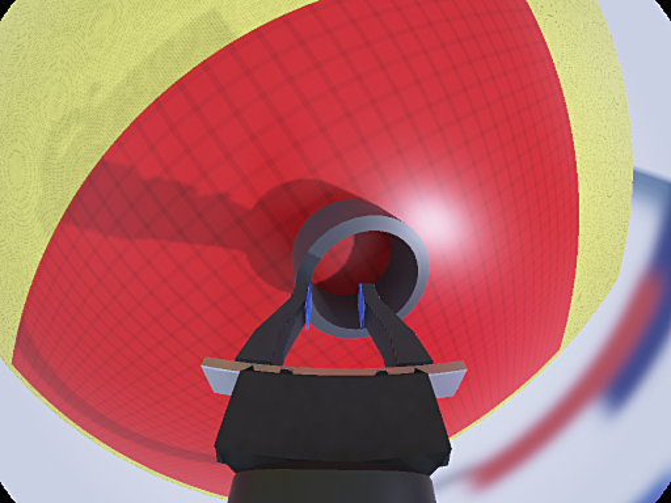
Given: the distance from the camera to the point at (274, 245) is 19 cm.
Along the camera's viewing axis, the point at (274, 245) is 19 cm out.
